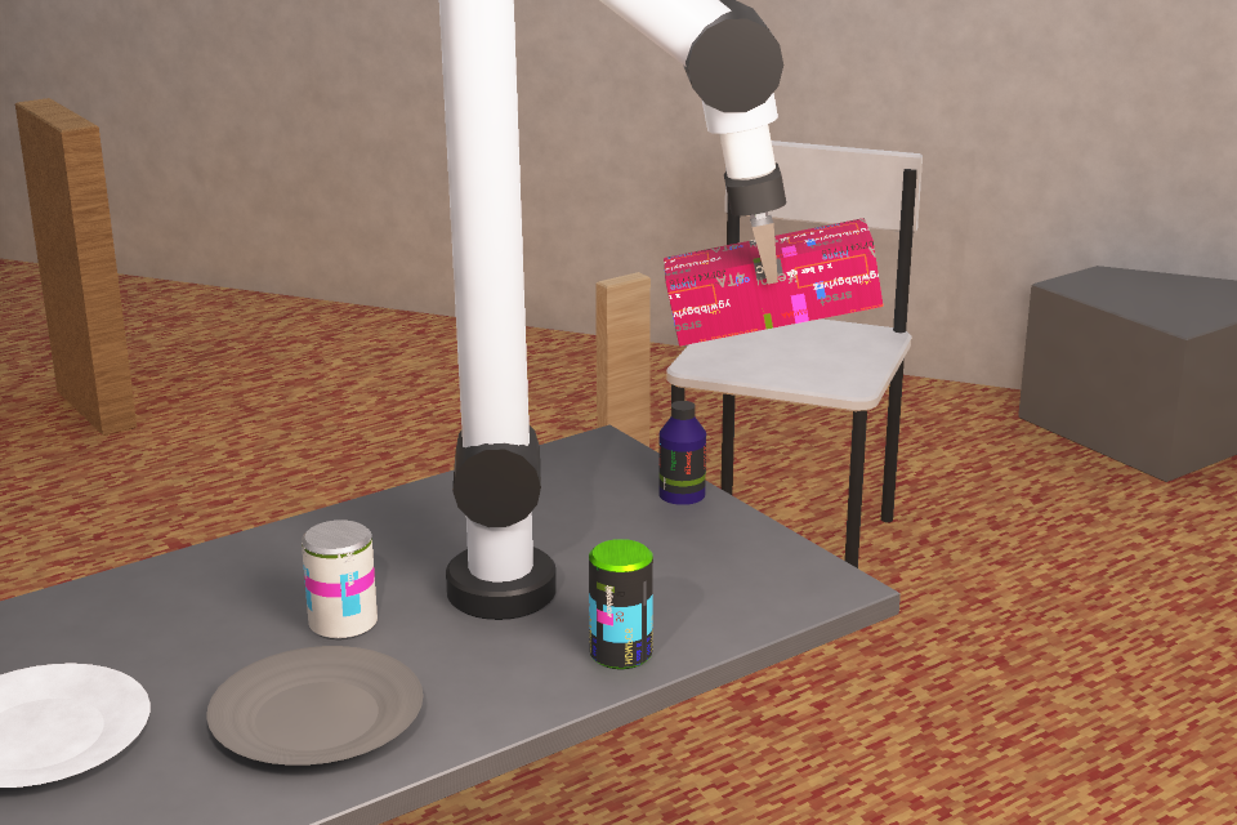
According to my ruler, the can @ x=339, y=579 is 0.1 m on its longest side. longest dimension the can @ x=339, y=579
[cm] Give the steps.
True size: about 10.0 cm (from the question)
Answer: 10.0 cm
